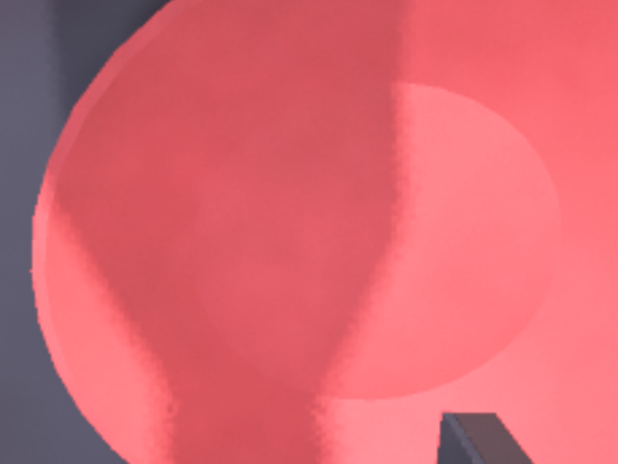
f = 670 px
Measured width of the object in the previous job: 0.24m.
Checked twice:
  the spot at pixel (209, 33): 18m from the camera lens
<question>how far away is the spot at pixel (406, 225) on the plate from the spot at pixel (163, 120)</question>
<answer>0.065m</answer>
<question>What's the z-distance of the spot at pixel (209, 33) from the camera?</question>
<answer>About 0.128m, going by the photo. Is 18m a typo?</answer>
